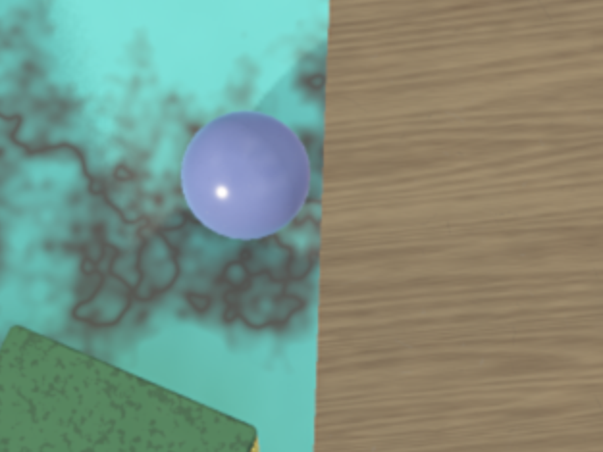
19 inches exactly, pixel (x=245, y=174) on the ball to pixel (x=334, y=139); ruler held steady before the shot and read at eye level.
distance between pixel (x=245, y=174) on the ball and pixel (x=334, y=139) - 19 inches
